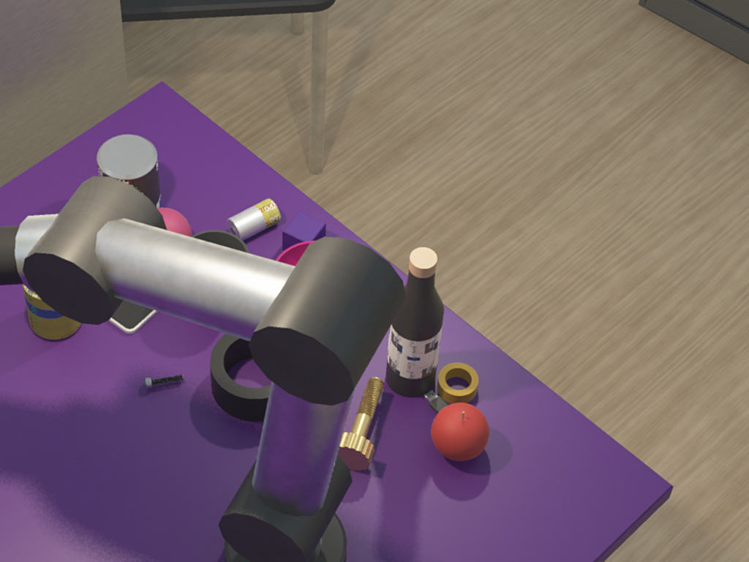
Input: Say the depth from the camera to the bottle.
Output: 6.5 ft
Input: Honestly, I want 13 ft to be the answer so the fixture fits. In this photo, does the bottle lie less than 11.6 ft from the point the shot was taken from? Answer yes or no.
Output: Yes
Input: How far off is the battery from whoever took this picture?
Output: 7.3 ft
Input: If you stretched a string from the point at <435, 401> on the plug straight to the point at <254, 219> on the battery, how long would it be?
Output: 1.1 ft
